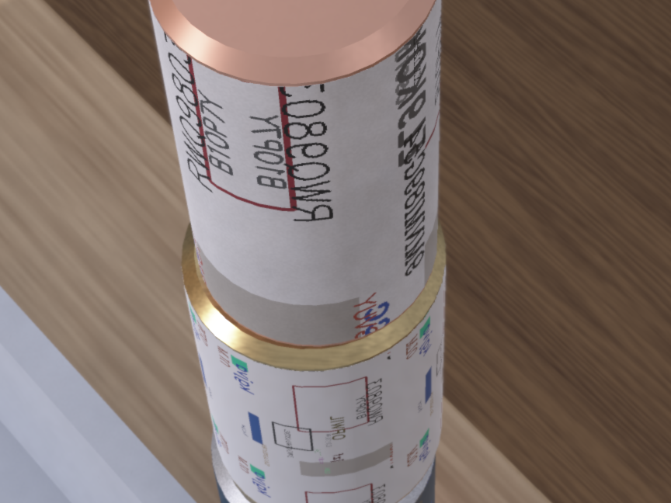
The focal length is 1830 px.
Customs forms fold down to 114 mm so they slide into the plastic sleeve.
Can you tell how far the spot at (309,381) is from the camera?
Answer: Its depth is about 497 mm.
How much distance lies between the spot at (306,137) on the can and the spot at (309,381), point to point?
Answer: Around 109 mm.
